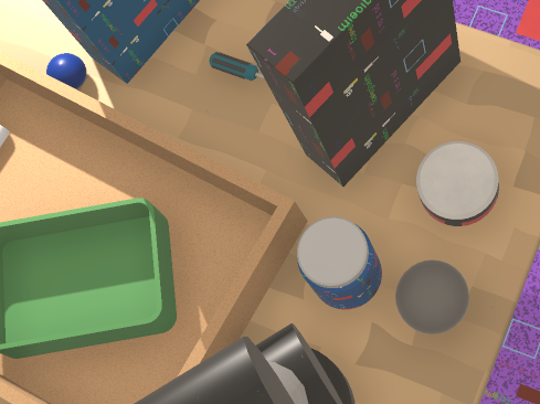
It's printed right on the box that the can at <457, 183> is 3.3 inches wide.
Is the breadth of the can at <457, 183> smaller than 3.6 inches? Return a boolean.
True
